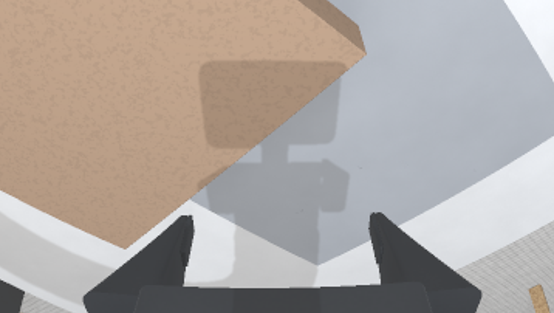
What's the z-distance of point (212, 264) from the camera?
about 0.423 metres
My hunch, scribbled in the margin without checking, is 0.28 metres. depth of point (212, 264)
about 0.423 metres
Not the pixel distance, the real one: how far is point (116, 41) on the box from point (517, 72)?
about 0.227 metres
